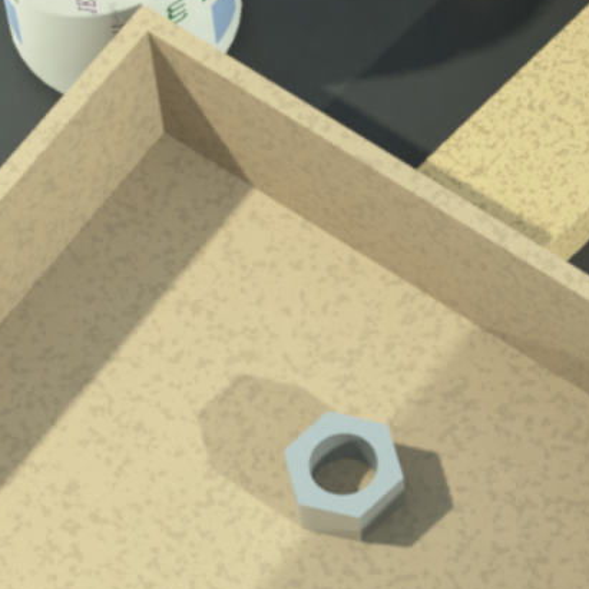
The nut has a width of 0.04 m.
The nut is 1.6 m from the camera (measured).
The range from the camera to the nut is 1.6 m.
